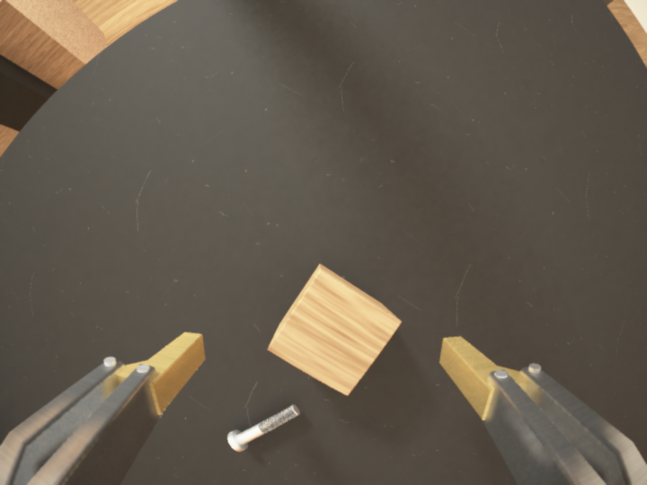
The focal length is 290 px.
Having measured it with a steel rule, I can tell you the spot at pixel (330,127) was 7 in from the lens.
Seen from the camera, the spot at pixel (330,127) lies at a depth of 7 in.
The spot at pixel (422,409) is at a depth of 7 in.
